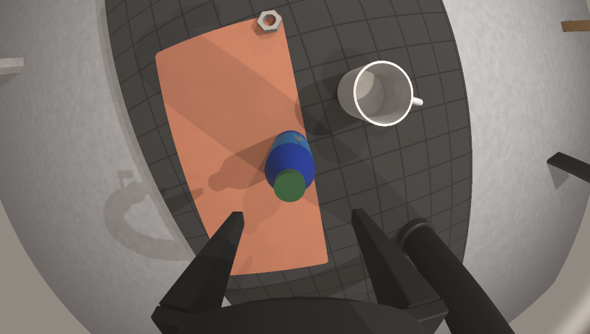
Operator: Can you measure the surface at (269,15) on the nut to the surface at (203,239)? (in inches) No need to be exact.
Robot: 17 in
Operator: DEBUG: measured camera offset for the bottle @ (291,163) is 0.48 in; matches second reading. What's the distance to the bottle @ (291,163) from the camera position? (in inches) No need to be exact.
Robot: 0.48 in can't be right. It looks like about 9 in.
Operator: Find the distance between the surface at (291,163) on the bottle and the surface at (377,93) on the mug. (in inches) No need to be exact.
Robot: 8 in
